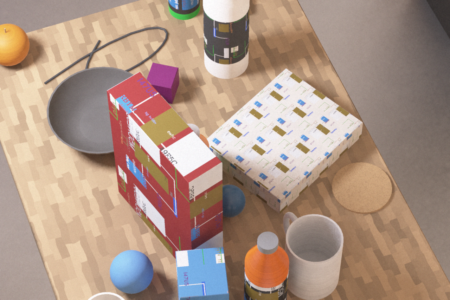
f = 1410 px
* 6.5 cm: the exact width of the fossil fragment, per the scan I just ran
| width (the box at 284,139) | 21 cm |
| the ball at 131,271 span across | 7 cm |
